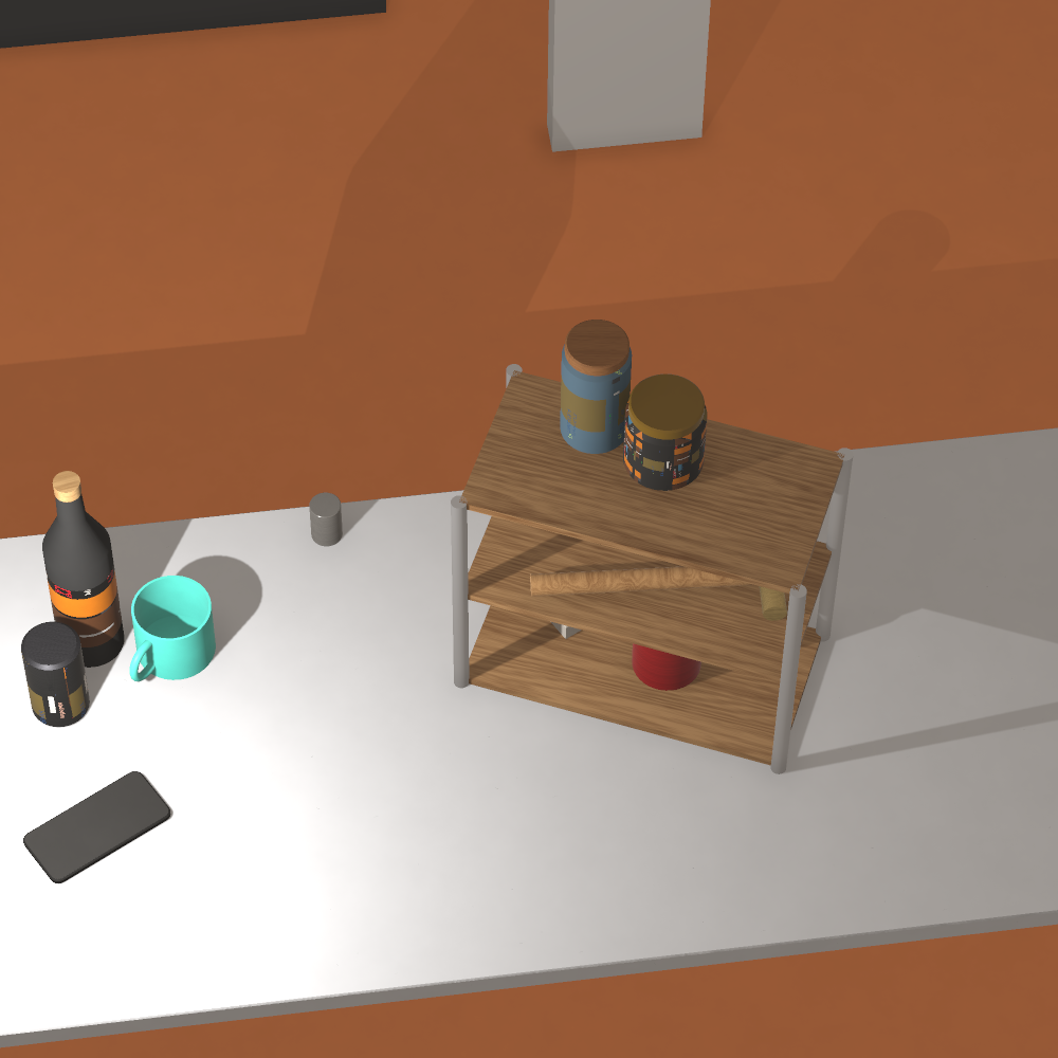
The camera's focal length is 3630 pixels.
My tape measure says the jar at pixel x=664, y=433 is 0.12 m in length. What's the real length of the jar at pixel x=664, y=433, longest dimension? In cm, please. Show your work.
True size = 12.0 cm (from the question)
No estimate is needed, so the answer is 12.0 cm.
